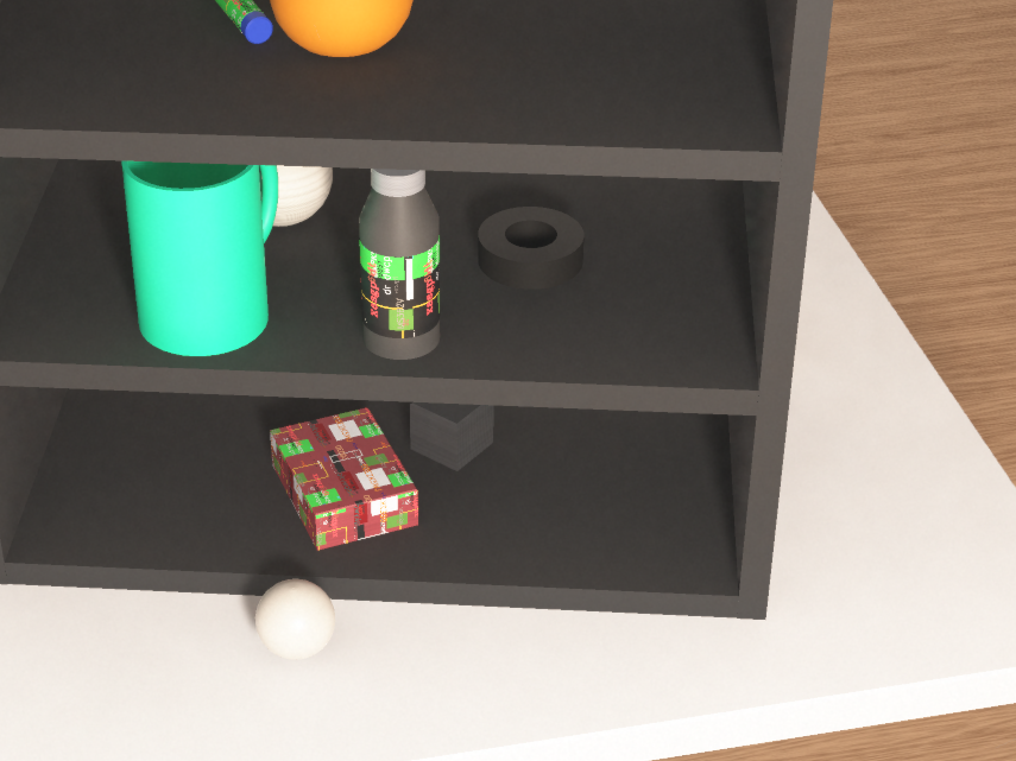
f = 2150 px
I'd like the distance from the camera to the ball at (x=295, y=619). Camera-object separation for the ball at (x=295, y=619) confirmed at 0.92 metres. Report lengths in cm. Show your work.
Depth = 92.0 cm (your figure)
No estimate is needed, so the answer is 92.0 cm.
